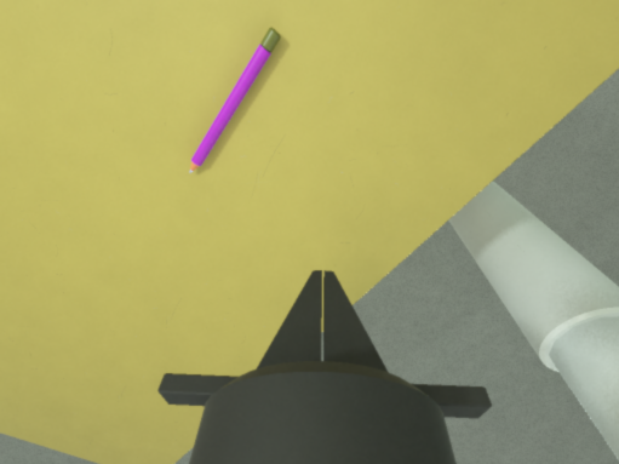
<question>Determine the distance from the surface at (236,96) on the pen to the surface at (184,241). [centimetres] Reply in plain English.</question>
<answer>The distance from the surface at (236,96) on the pen to the surface at (184,241) is 13.1 centimetres.</answer>
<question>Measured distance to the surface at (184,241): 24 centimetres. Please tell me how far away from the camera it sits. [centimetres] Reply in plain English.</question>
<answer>The depth of the surface at (184,241) is 24 centimetres.</answer>
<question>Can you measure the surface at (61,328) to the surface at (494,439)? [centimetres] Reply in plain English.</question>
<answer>The Euclidean distance from the surface at (61,328) to the surface at (494,439) measures 226.6 centimetres.</answer>
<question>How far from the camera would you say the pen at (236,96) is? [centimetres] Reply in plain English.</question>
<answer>The pen at (236,96) is at a depth of 17.3 centimetres.</answer>
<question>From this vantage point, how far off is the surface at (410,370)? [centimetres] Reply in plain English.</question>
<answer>Relative to the camera, the surface at (410,370) sits at a depth of 145.9 centimetres.</answer>
